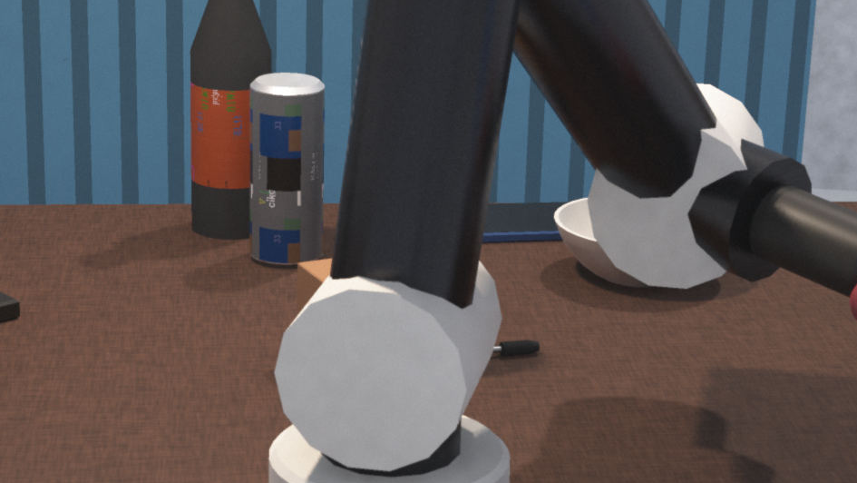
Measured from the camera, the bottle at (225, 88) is 1.47 m away.
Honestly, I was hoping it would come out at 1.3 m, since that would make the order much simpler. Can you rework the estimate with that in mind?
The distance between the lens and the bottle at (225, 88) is 1.47 m.
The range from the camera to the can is 1.43 m.
